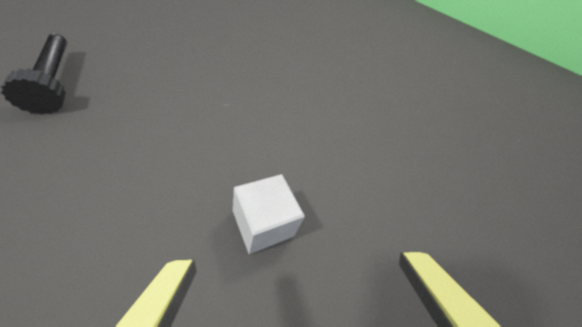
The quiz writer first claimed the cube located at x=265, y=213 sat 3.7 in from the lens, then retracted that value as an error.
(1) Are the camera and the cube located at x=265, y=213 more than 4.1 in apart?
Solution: yes
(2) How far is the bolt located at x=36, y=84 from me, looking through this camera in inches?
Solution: Its depth is about 6.2 in.
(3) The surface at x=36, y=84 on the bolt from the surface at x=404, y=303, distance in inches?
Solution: About 10.4 in, straight-line.
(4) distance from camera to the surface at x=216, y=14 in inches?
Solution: Roughly 13.2 in from the viewpoint.
